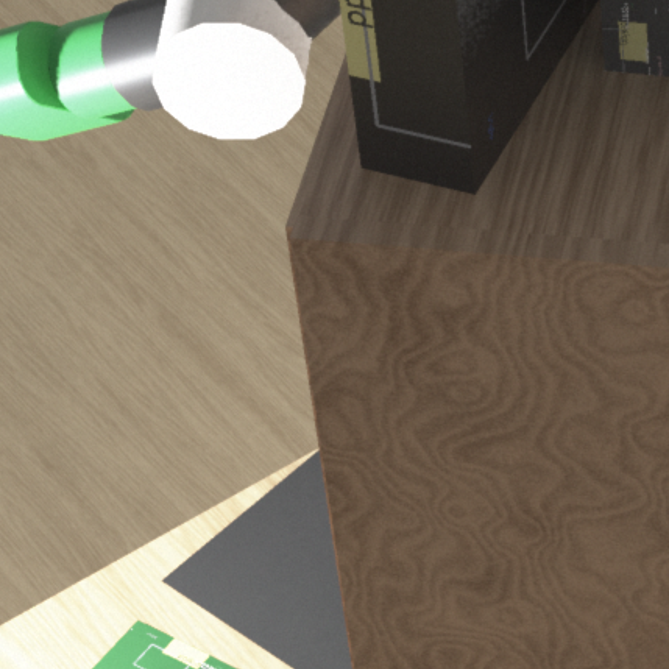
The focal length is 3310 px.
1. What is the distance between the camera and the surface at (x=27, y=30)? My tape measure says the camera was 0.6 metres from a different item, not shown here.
approximately 1.79 metres
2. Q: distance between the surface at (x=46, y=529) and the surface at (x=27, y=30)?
approximately 1.4 metres
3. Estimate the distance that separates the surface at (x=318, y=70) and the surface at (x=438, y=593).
approximately 2.14 metres
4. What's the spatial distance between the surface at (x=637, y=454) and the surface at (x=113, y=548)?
approximately 1.75 metres
